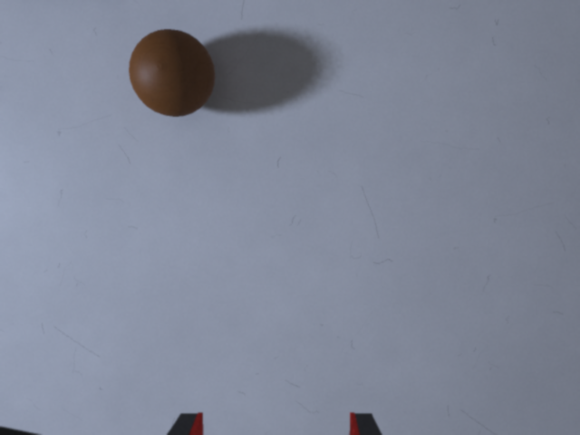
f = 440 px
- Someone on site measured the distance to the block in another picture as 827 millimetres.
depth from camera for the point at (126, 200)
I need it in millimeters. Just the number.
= 239
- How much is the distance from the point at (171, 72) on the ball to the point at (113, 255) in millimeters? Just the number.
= 111
